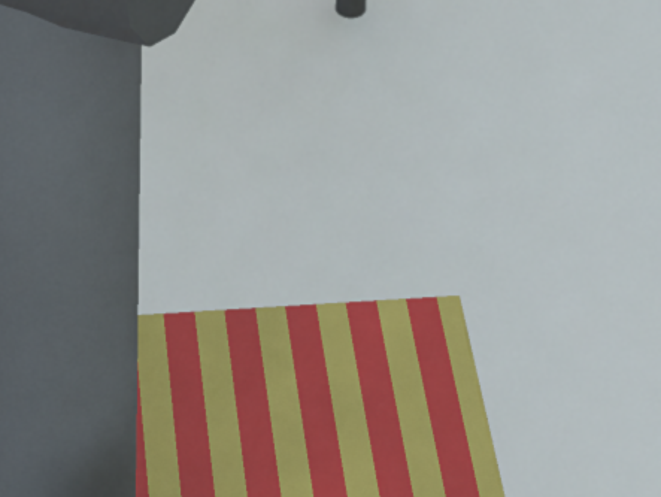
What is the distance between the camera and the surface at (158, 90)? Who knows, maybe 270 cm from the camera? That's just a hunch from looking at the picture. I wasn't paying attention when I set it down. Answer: Seen from the camera, the surface at (158, 90) lies at a depth of 210.5 cm.
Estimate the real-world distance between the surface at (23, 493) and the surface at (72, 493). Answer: The Euclidean distance from the surface at (23, 493) to the surface at (72, 493) measures 1.2 cm.
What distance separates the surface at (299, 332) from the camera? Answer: Along the camera's viewing axis, the surface at (299, 332) is 99.8 cm out.
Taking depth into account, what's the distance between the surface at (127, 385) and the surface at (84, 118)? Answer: Measured in 3D, the distance from the surface at (127, 385) to the surface at (84, 118) is 8.6 cm.
